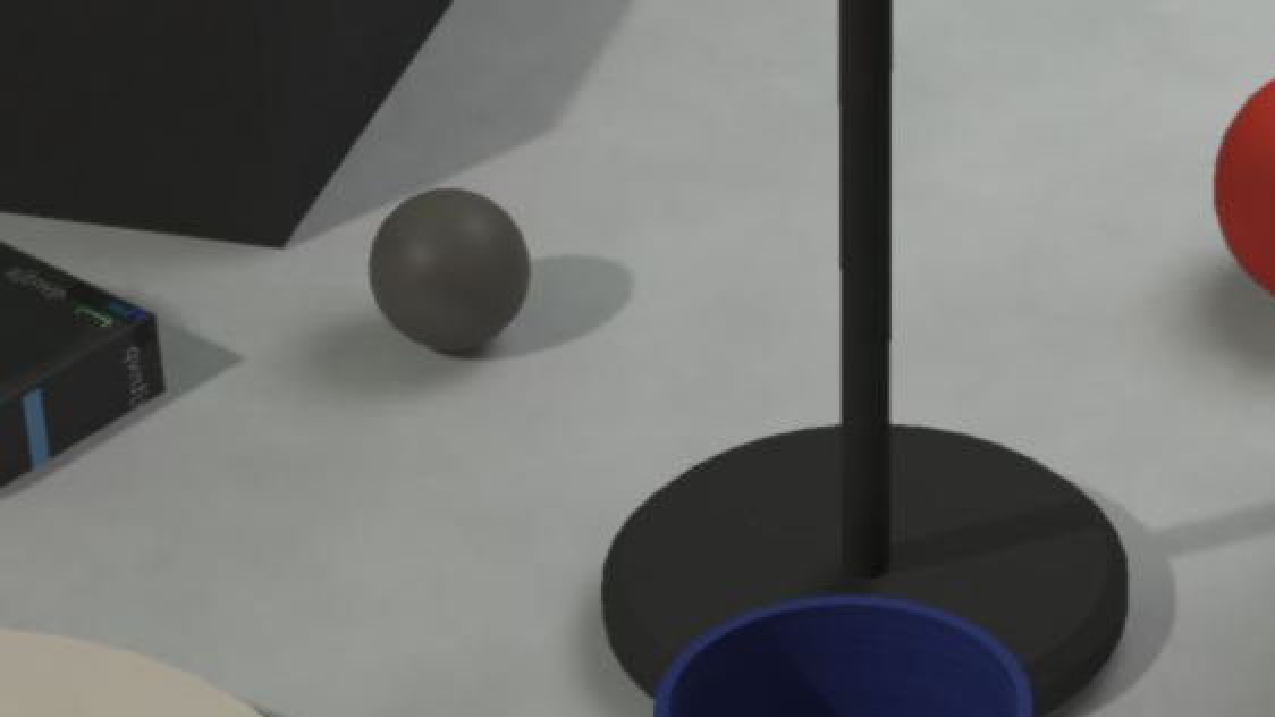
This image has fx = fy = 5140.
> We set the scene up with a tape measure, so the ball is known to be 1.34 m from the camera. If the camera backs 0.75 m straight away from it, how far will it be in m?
That would be 2.09 m.
